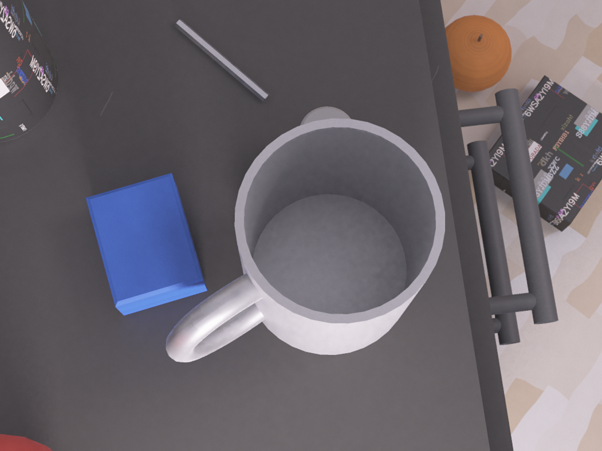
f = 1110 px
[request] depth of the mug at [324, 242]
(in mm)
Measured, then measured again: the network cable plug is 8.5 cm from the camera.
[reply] About 450 millimetres
